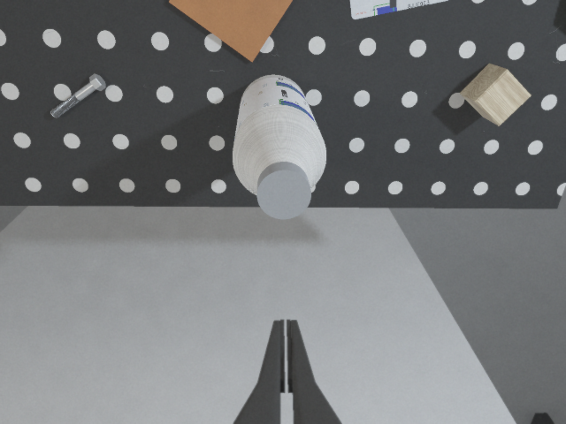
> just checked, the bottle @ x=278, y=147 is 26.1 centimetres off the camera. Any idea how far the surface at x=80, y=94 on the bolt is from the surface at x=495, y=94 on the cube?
36.6 centimetres
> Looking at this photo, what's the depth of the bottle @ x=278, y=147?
26.1 centimetres
